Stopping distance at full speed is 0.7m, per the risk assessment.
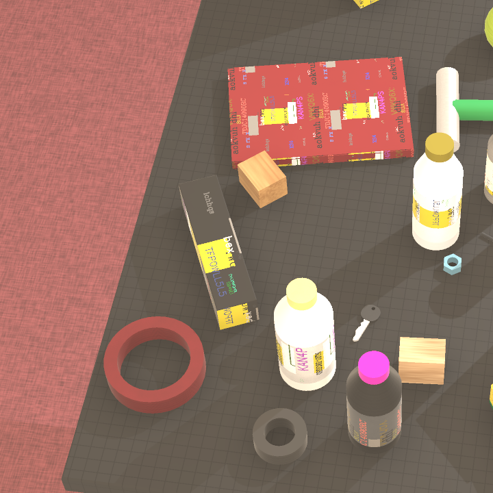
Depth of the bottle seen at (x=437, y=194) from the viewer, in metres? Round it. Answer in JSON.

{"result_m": 1.6}

